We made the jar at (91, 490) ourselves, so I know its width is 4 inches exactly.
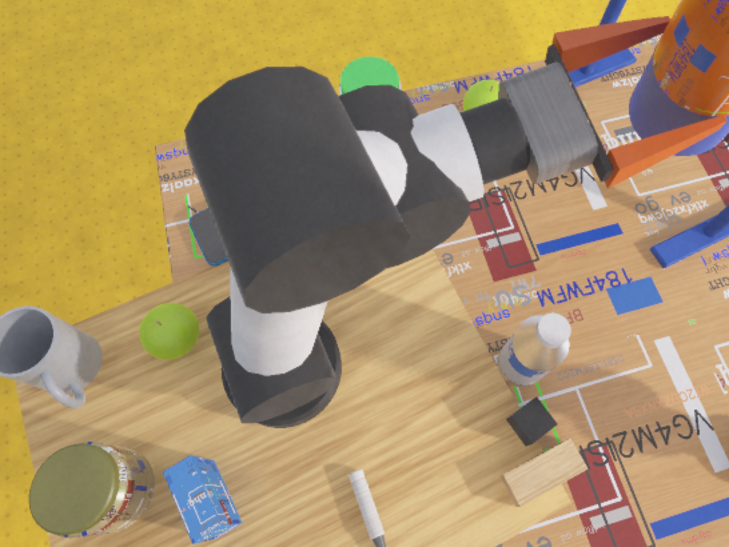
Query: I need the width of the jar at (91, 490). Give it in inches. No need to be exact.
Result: 4 inches.
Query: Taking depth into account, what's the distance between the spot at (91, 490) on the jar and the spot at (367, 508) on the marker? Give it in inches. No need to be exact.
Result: About 9 inches.
